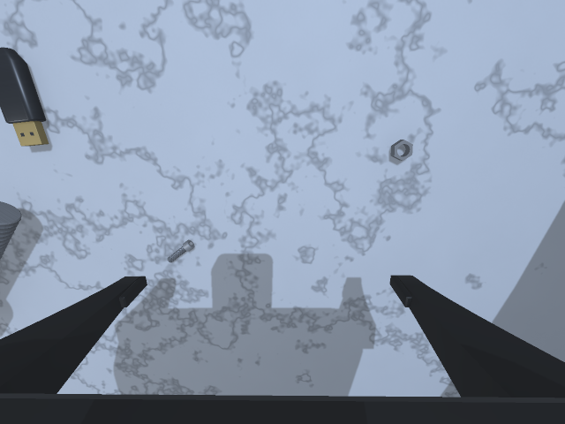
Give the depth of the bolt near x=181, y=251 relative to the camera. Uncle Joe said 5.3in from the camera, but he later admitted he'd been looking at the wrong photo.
6in
